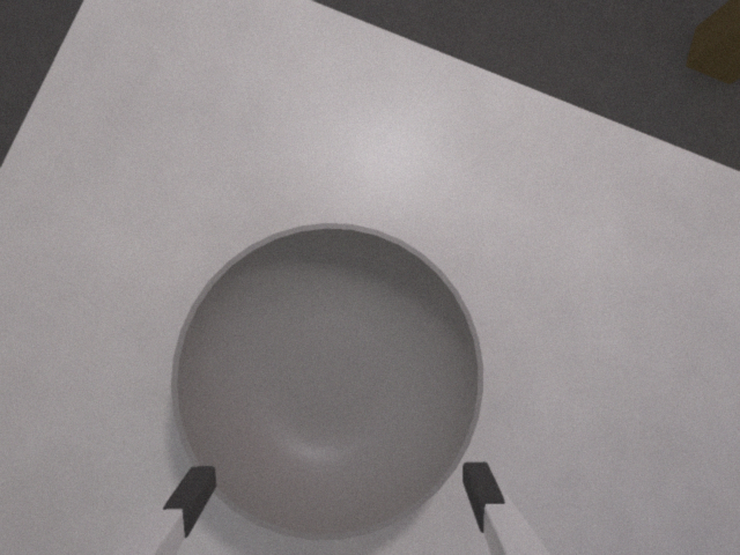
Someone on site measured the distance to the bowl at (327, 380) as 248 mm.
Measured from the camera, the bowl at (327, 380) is 248 mm away.
